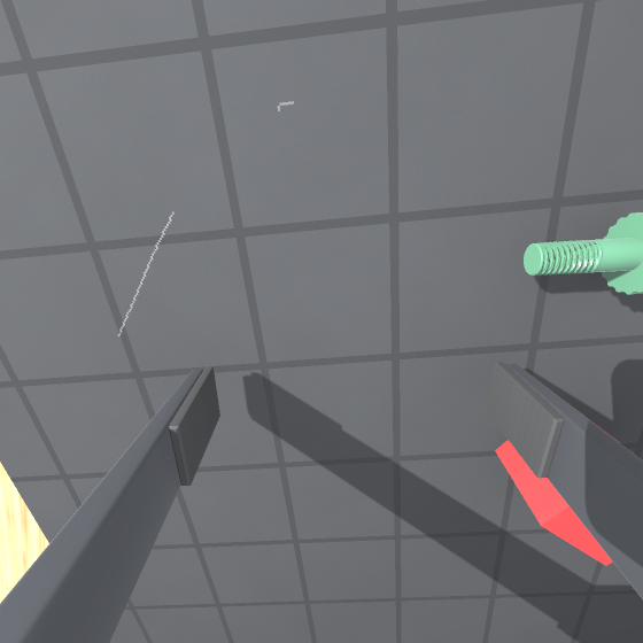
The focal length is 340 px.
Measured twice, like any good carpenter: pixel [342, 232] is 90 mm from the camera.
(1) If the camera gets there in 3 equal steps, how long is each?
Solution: 30 mm.
